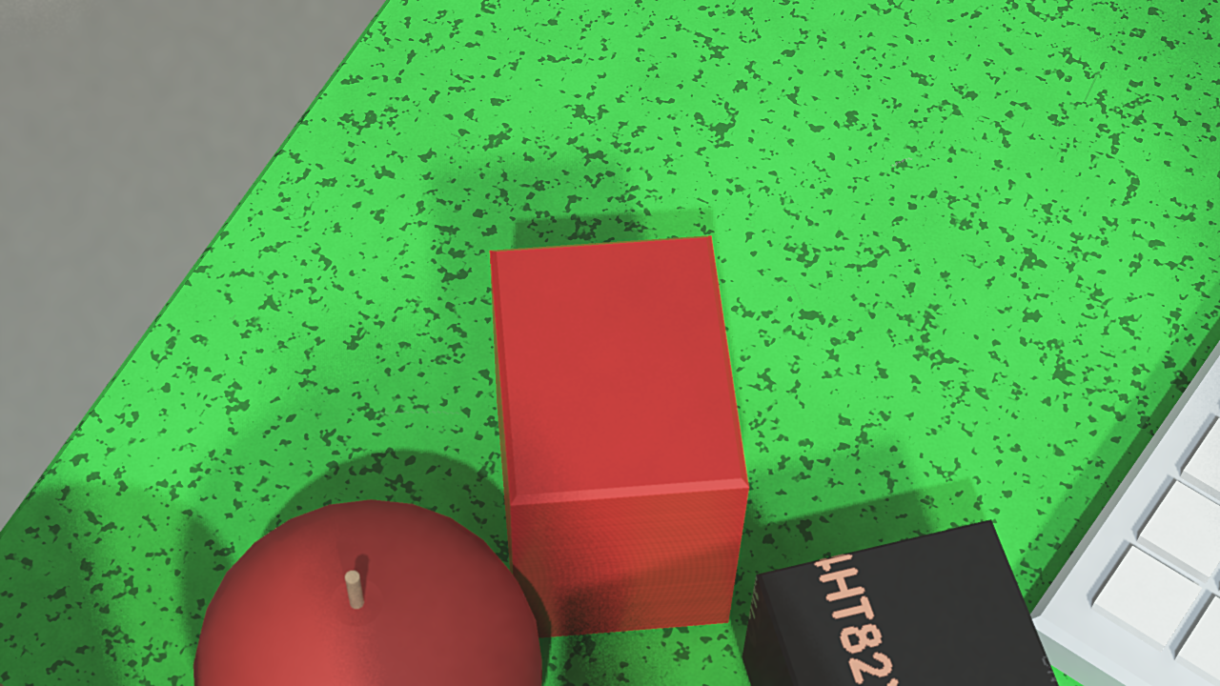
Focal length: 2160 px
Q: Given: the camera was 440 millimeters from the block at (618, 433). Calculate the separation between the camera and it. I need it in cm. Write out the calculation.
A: Depth ~ 44.0 cm (your figure)
There's nothing to calculate: the depth is 44.0 cm.
